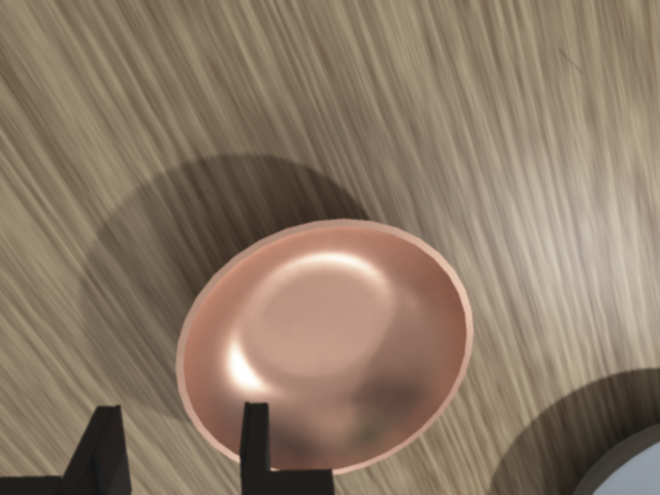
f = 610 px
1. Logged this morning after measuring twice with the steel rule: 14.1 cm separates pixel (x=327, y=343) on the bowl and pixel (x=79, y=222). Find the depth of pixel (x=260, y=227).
29.9 cm
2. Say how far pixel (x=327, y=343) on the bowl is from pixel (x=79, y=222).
14.1 cm
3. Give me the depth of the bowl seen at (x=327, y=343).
32.9 cm
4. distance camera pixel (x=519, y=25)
28.7 cm
